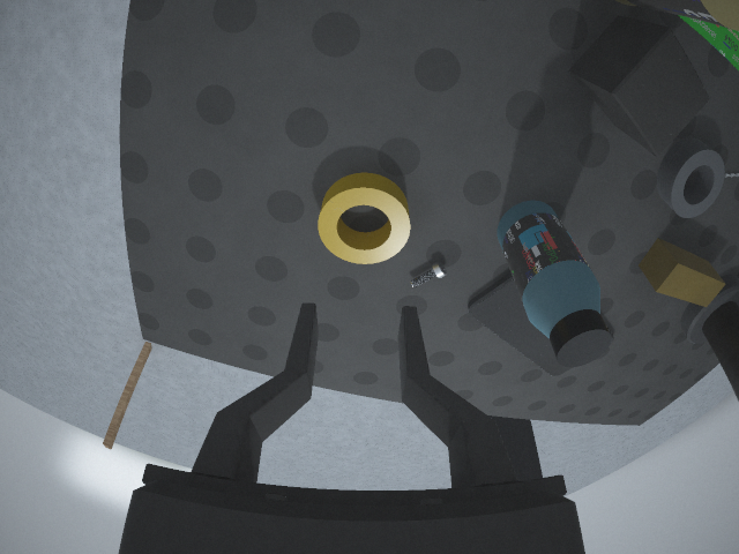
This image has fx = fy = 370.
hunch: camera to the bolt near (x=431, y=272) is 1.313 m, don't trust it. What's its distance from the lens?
Around 0.252 m.
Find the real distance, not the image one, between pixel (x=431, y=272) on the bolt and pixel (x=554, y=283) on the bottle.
Around 0.098 m.
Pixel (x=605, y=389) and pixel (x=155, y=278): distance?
Around 0.506 m.
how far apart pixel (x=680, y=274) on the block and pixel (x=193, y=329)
Around 0.417 m.
